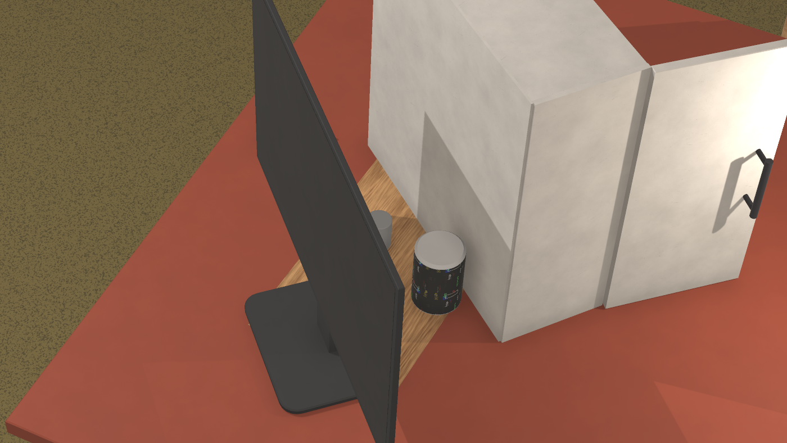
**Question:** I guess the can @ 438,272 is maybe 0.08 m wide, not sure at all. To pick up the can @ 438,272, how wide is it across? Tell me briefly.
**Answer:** Approximately 0.07 m.

